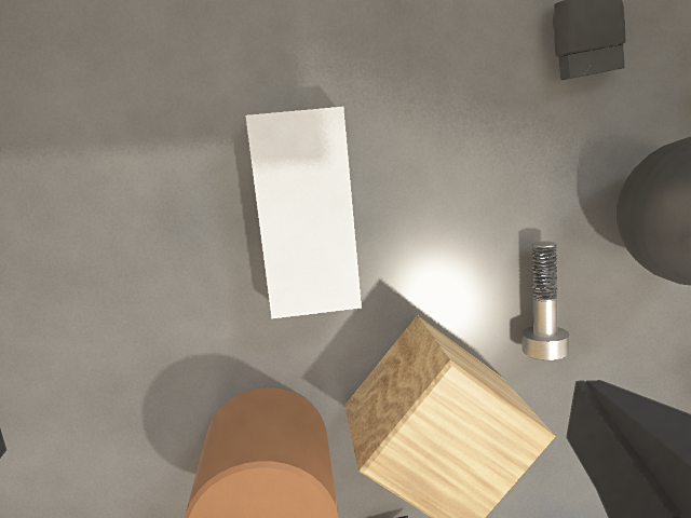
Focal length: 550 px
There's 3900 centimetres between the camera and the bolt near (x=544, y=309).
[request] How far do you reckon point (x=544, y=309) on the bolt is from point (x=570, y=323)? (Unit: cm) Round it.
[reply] 3 centimetres
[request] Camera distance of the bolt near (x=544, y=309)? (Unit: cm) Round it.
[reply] It looks closer to 23 centimetres, so I'd double-check that 3900 centimetres.
